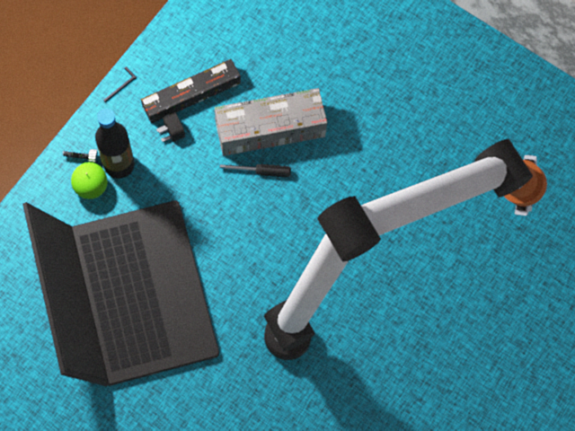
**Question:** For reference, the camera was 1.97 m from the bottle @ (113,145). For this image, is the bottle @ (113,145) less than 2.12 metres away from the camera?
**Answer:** Yep.

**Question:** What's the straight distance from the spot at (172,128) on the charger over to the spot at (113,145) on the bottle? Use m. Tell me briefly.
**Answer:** 0.16 metres

